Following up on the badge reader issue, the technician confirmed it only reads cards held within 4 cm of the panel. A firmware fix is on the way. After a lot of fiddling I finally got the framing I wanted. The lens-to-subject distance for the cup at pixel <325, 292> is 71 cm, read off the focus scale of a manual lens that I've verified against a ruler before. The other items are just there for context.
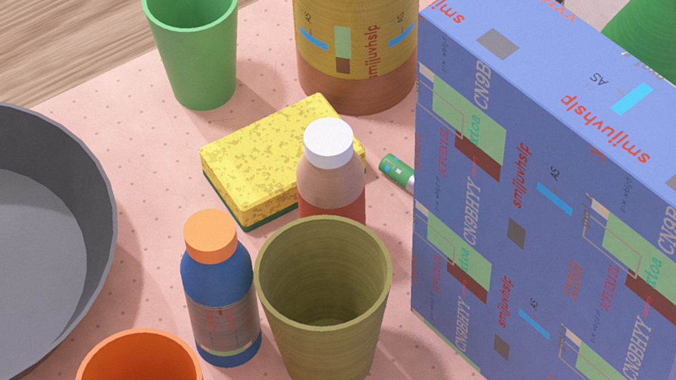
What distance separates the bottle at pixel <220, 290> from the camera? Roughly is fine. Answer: The range from the camera to the bottle at pixel <220, 290> is 66 cm.
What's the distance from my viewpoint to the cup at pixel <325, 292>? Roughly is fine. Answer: The range from the camera to the cup at pixel <325, 292> is 71 cm.
